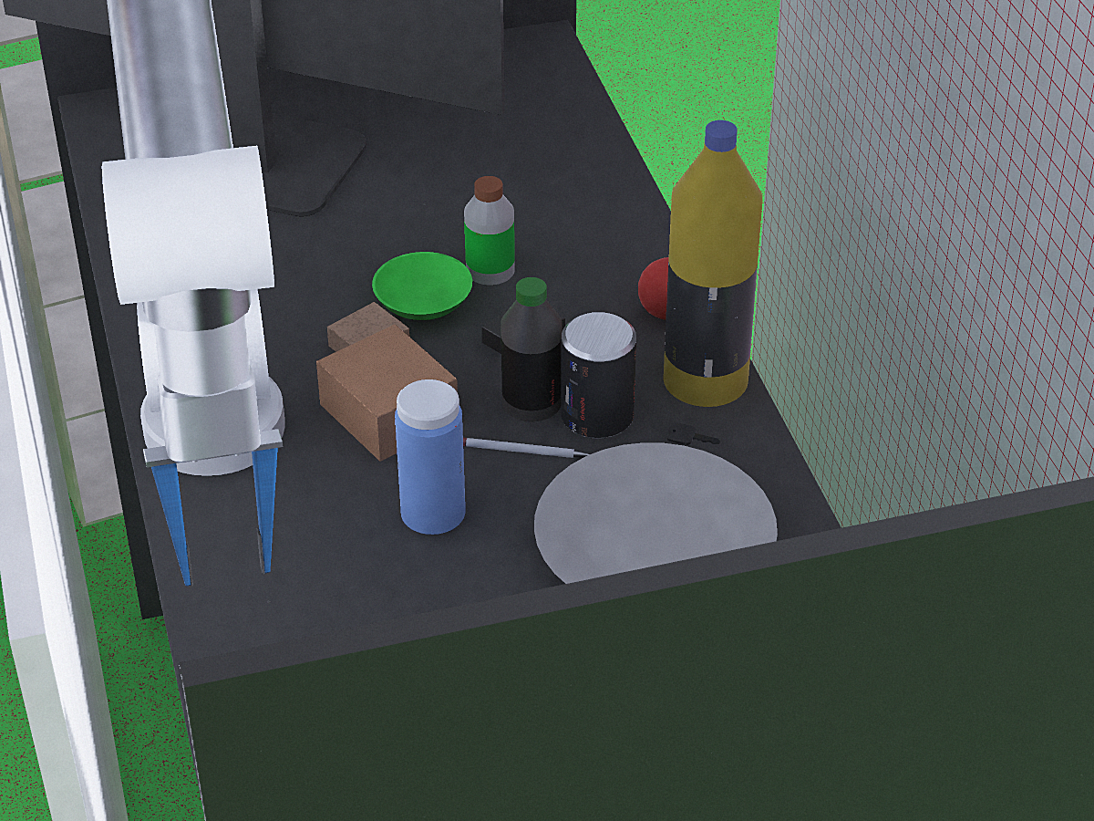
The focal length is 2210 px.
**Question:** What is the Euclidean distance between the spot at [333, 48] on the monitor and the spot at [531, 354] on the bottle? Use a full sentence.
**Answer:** From the spot at [333, 48] on the monitor to the spot at [531, 354] on the bottle it is 0.48 m.

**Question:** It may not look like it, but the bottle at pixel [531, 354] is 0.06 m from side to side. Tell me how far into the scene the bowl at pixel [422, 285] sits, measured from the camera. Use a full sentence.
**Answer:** Along the camera's viewing axis, the bowl at pixel [422, 285] is 2.46 m out.

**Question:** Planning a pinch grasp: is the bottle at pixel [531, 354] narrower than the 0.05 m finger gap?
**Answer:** no

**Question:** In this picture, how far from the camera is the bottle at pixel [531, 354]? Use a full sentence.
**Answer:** The bottle at pixel [531, 354] is at a depth of 2.23 m.

